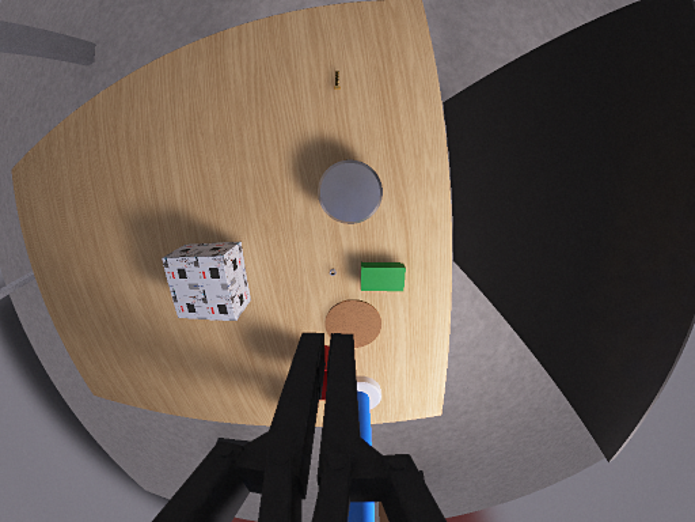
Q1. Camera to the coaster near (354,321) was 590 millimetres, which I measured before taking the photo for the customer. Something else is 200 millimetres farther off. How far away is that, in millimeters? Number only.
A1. 790

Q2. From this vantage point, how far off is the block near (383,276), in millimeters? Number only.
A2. 527

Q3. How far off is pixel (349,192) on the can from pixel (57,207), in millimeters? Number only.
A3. 879

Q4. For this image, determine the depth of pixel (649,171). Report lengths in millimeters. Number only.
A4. 305

